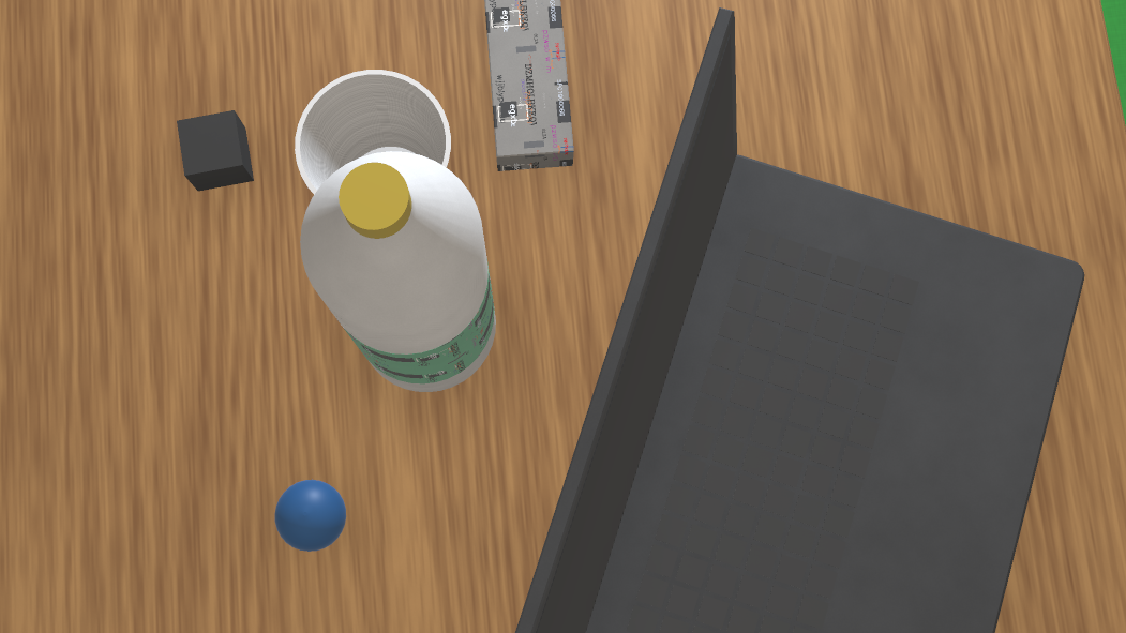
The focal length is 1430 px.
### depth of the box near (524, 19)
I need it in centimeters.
92.4 cm

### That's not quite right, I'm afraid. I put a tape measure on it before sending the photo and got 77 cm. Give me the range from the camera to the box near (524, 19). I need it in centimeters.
77 cm

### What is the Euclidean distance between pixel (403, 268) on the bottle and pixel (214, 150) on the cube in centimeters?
25.1 cm

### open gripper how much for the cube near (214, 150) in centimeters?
3.5 cm

